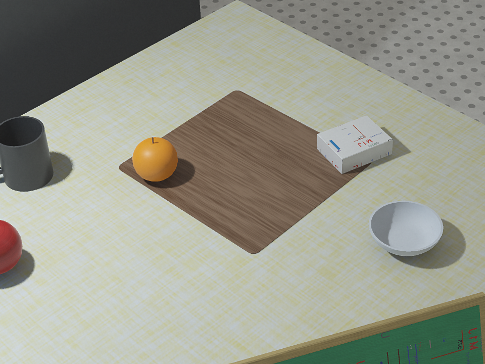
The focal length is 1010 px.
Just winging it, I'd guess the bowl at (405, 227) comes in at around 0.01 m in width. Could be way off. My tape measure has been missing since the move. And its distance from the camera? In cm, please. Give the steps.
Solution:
Actual span ≈ 9.5 cm
Edge pixels: (369, 228), (442, 228)
Span in the image = 442 - 369 = 73 px
Depth = focal length * actual span / span in the image = 1010 * 9.5 / 73 = 131.4 cm
